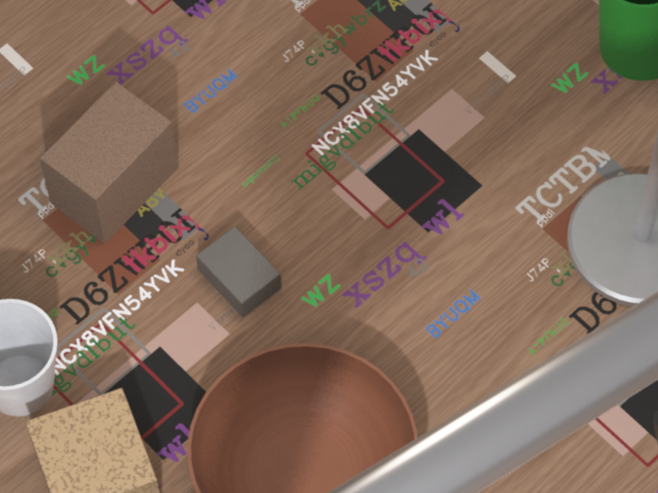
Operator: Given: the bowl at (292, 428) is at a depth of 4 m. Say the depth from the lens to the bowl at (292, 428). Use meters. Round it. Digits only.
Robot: 4
